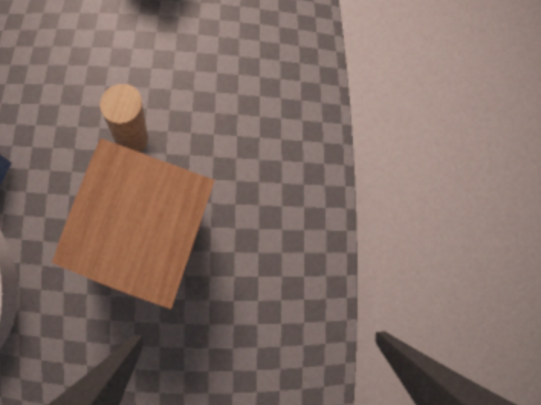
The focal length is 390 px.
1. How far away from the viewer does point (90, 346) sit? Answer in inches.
About 7.9 in
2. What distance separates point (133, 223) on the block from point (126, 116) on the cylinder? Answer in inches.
About 2.2 in
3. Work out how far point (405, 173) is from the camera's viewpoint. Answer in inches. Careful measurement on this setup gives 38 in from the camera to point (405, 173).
38 in
